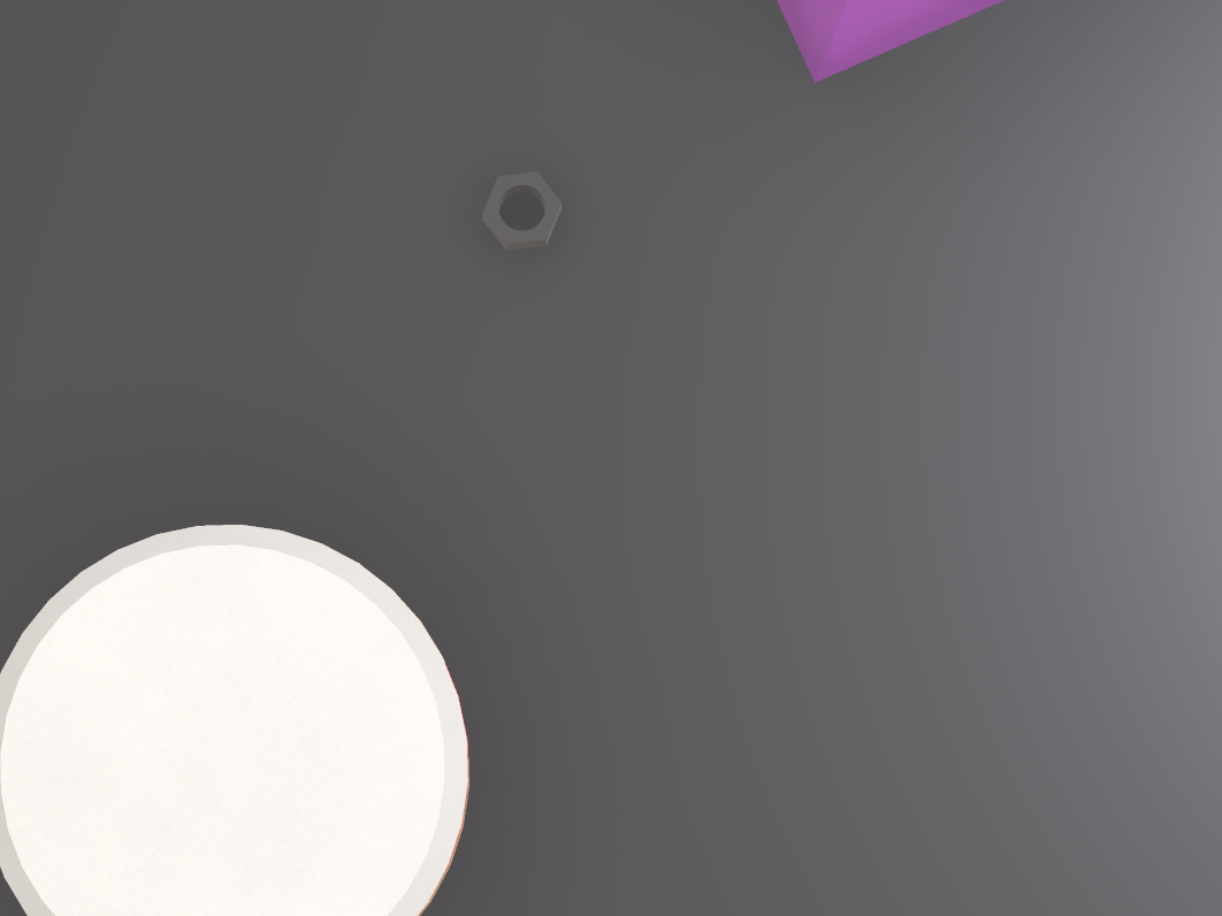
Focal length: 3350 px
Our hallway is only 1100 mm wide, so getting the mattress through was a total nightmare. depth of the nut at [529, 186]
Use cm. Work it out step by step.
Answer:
Actual span ≈ 1.4 cm
Edge pixels: (483, 216), (561, 205)
Span in the image = √((561 - 483)² + (216 - 205)²) = 79 px
Distance from the camera = focal length × actual span / span in the image = 3350 × 1.4 / 79 = 59.4 cm
